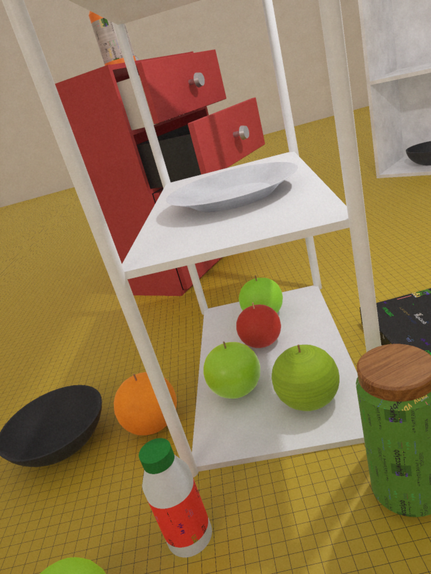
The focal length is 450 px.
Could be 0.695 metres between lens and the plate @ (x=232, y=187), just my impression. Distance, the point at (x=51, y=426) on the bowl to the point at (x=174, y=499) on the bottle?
0.334 metres
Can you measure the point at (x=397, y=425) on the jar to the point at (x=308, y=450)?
0.168 metres
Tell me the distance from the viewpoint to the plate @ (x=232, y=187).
0.6 metres
